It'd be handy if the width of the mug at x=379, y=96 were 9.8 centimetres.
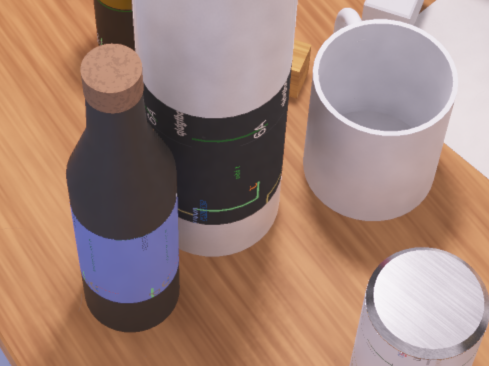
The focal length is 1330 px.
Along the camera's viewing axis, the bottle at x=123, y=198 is 69.7 centimetres out.
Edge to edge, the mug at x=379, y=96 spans 8.6 centimetres.
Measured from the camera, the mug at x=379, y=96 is 89.5 centimetres away.
